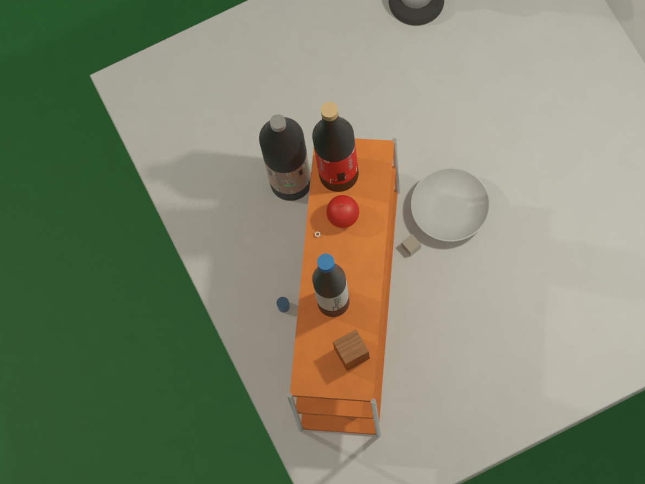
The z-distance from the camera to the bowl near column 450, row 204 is 11.6 ft.
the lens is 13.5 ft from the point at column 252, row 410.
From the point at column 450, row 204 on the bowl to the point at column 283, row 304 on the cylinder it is 1.3 ft.
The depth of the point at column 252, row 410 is 13.5 ft.
